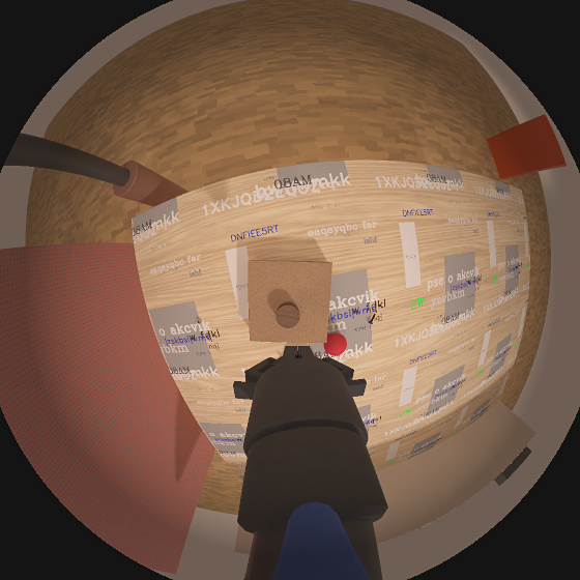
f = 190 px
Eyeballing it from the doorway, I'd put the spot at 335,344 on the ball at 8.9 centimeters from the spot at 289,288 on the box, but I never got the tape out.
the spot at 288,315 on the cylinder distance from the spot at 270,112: 133.1 centimeters.
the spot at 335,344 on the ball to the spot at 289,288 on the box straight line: 12.3 centimeters.
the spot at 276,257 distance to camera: 33 centimeters.
